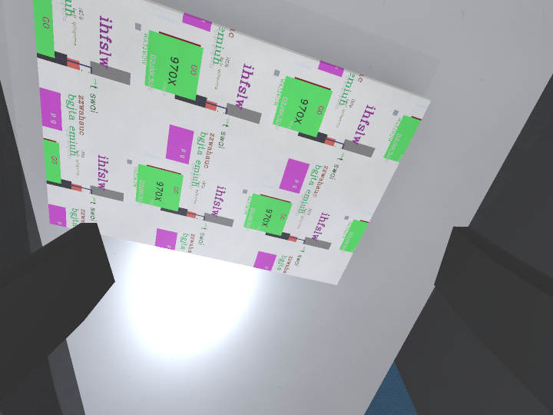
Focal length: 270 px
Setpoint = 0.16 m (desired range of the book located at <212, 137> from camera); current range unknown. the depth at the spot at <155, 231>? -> Roughly 0.183 m
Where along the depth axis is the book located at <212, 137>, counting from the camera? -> Roughly 0.156 m
